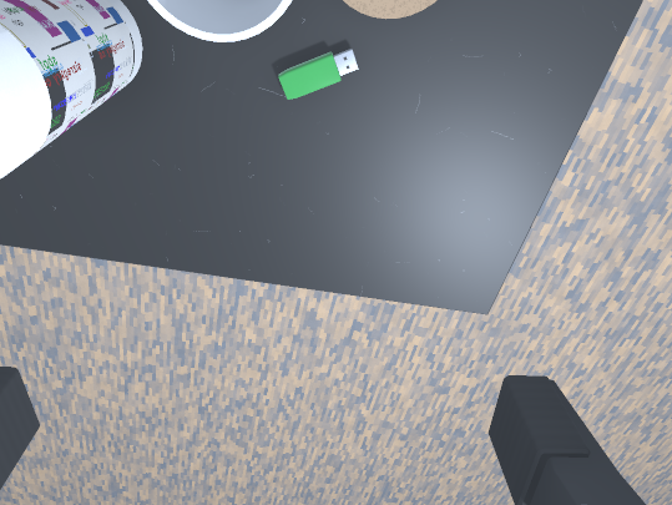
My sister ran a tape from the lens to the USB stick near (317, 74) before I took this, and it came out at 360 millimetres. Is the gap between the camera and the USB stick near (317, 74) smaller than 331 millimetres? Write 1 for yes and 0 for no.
0
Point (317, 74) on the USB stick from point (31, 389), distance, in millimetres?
Approximately 2305 millimetres
